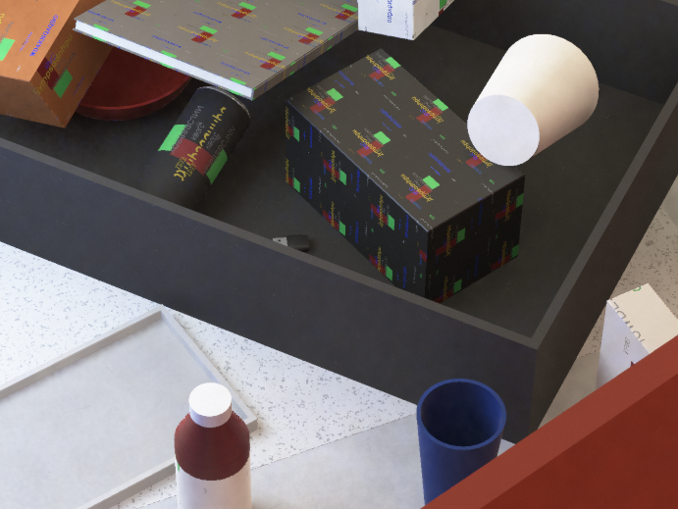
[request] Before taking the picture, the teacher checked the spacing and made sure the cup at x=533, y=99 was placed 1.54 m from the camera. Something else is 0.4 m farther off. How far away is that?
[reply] That comes to 1.94 m.
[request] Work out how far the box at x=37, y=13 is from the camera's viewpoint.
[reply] The camera is 1.6 m from the box at x=37, y=13.
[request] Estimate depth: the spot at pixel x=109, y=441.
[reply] 1.51 m.
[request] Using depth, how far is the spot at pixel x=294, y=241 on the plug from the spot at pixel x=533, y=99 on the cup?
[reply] Straight line: 0.18 m.
